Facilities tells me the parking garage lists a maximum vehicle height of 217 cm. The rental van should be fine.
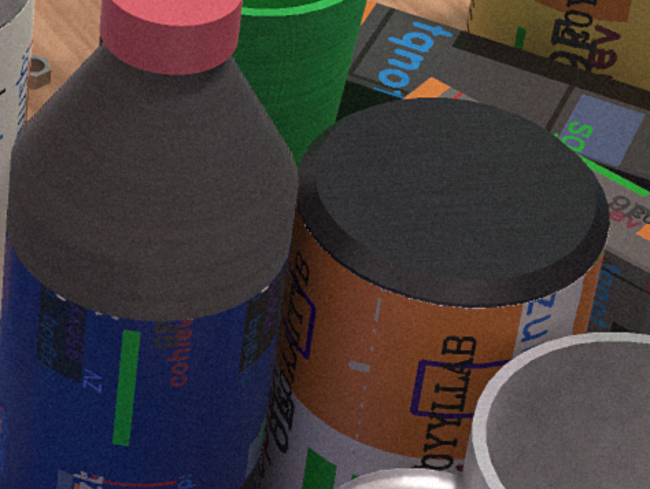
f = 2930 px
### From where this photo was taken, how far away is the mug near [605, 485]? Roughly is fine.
About 70 cm.

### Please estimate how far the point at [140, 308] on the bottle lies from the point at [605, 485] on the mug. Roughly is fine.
About 13 cm.

